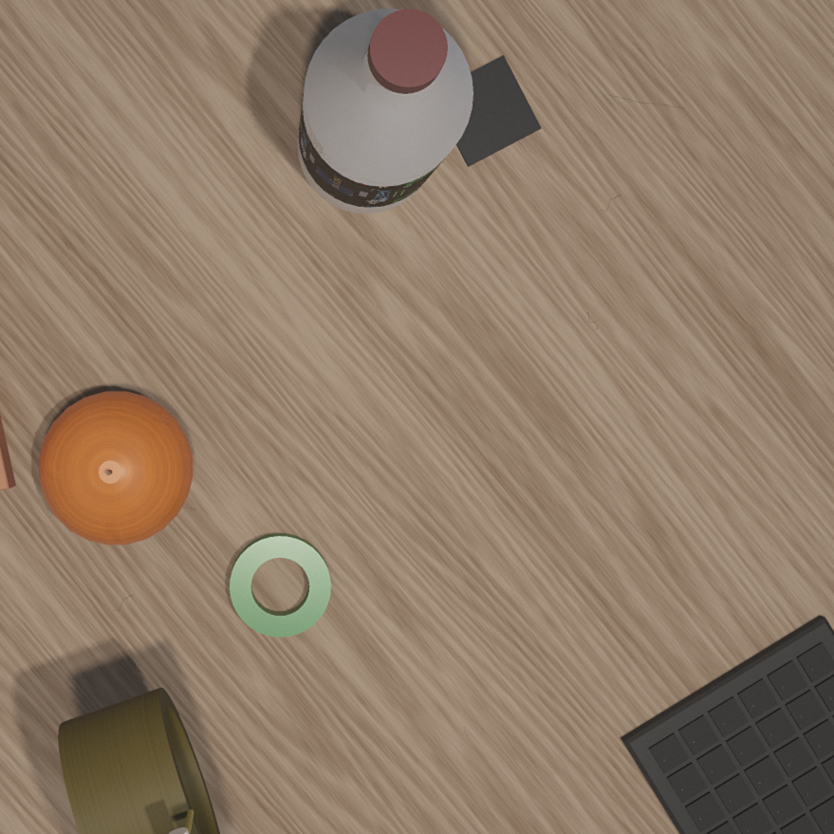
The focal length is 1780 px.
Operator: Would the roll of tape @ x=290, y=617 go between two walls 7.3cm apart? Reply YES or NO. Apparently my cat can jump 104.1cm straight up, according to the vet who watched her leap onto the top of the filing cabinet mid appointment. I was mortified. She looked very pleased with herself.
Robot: YES.
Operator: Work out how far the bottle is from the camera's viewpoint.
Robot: 74.7cm.
